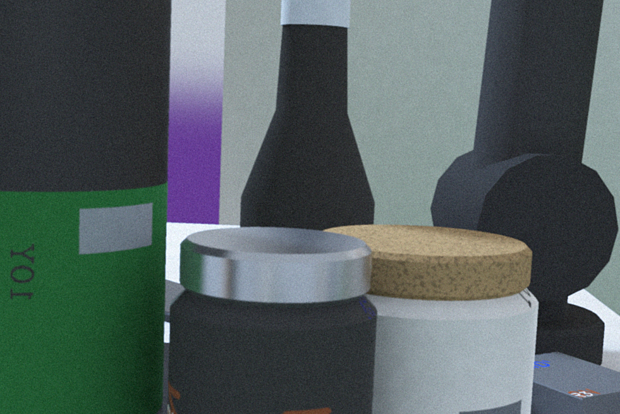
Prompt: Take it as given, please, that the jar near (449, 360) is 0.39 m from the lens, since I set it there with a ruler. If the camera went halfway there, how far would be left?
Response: 0.195 m.

